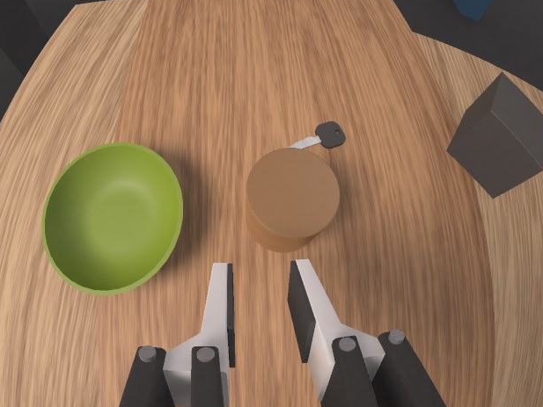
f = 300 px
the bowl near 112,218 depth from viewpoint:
19.3 cm
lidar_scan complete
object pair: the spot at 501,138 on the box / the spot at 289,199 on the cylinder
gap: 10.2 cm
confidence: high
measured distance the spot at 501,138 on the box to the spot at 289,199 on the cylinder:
10.2 cm
